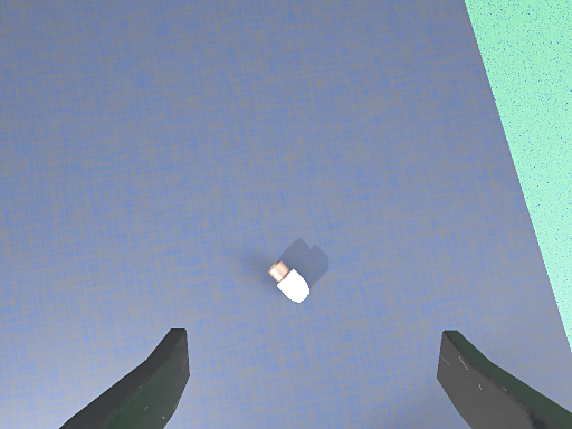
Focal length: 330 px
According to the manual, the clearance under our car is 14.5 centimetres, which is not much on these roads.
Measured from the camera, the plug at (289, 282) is 25.8 centimetres away.
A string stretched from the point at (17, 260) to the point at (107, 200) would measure 8.9 centimetres.
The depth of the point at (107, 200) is 28.2 centimetres.
